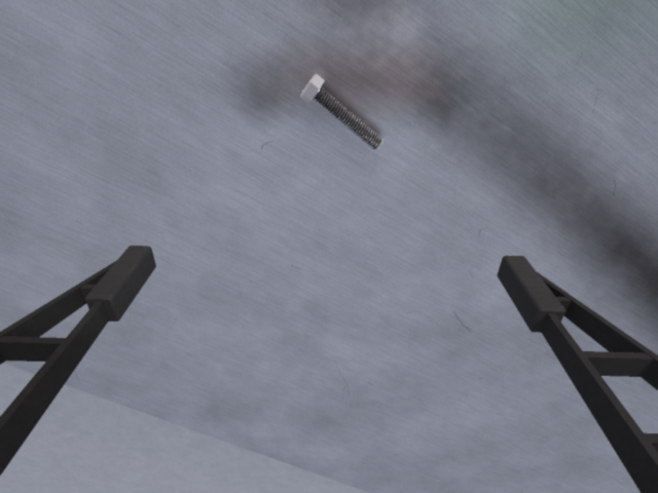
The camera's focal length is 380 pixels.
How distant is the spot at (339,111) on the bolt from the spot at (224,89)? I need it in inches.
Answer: My estimate is 1.9 inches.
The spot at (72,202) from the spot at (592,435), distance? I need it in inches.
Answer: About 14.3 inches, straight-line.
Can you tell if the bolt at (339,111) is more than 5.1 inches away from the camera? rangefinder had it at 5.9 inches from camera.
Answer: yes
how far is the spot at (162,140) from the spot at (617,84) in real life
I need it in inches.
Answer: I get 7.2 inches.
